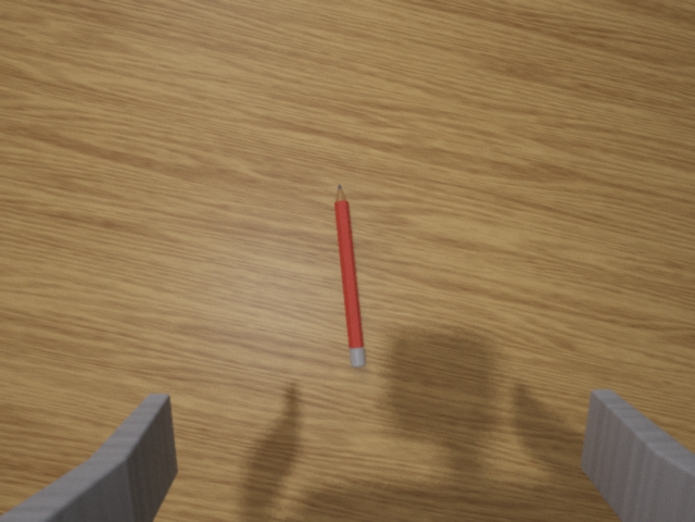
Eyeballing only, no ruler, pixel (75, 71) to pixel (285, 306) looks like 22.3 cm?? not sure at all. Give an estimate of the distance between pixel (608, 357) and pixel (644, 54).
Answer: 23.8 cm.
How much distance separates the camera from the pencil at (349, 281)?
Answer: 30.7 cm.
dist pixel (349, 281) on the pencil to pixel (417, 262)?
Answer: 5.2 cm.
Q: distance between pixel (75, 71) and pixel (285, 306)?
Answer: 22.6 cm.
